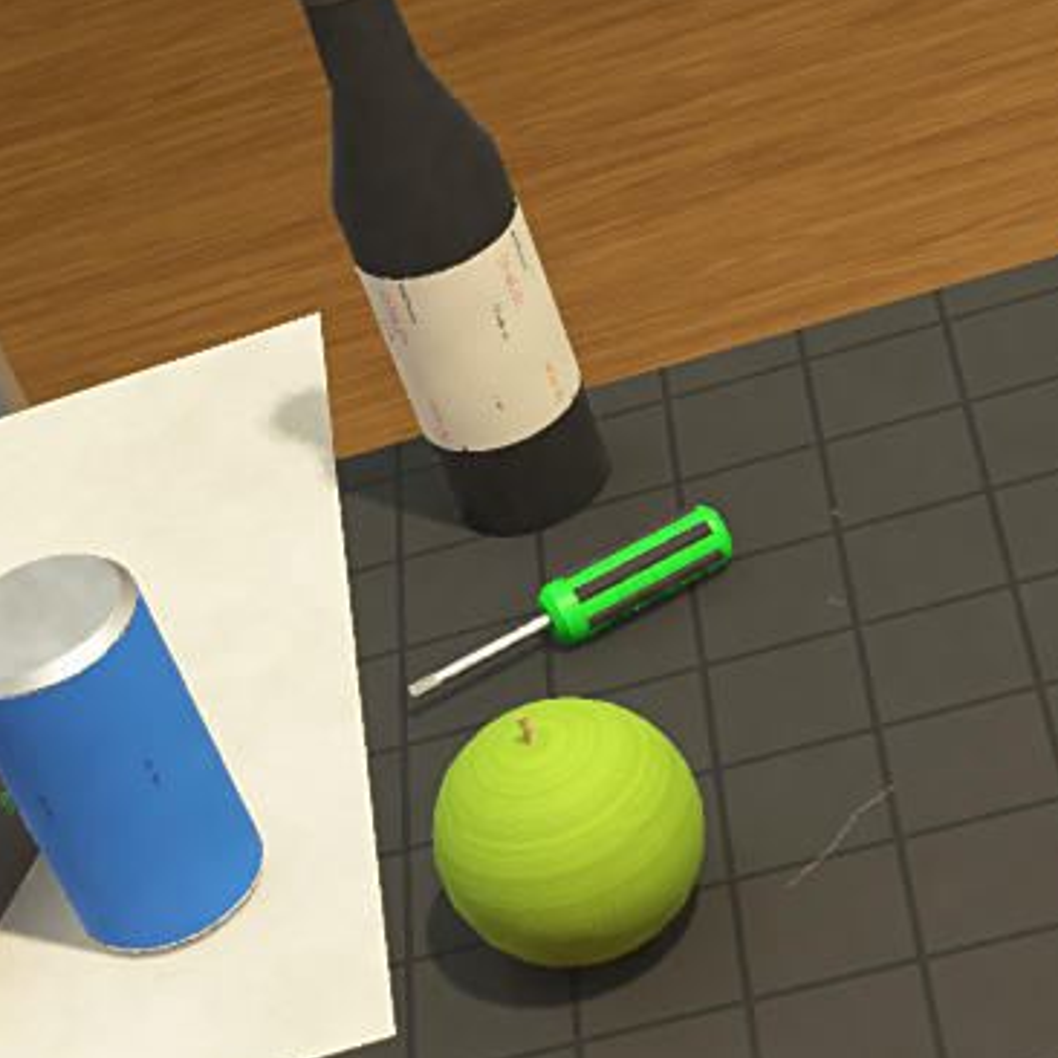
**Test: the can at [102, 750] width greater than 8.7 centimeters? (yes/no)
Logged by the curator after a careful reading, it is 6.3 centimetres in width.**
No.

